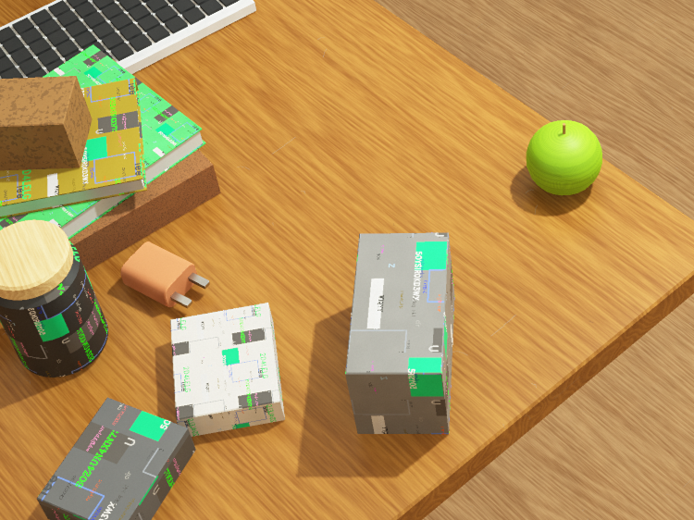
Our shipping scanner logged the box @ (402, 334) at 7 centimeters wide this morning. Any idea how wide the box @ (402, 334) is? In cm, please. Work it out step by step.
True size = 7.0 cm (as stated)
Answer: 7.0 cm
